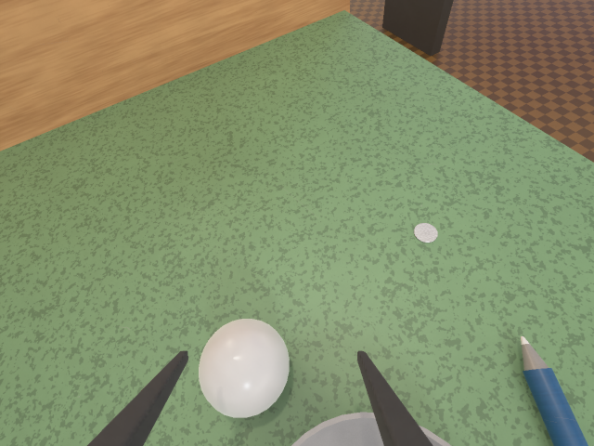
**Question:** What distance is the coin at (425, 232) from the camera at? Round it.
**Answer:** About 30 cm.

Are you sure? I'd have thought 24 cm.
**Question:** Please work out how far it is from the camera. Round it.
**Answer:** Depth: 30 cm.

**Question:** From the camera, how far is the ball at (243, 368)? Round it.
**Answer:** Close to 19 cm.

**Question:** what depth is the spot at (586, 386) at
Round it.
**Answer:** 22 cm or so.

